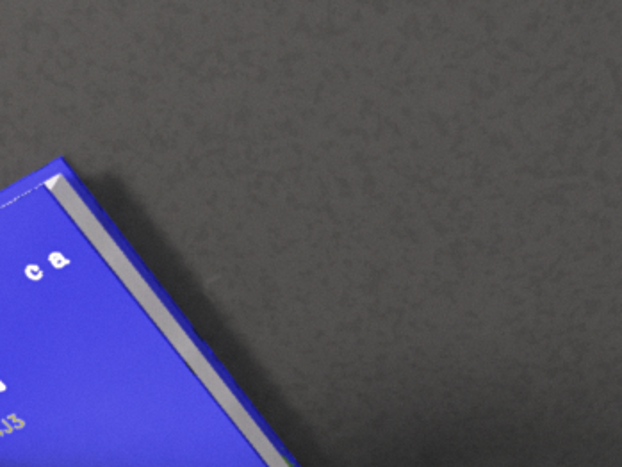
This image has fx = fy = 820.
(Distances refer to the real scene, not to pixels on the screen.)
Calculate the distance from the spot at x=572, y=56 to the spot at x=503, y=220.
about 2.6cm
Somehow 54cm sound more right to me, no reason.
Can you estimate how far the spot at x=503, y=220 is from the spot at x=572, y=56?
about 2.6cm
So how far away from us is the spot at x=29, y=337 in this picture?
about 12.9cm
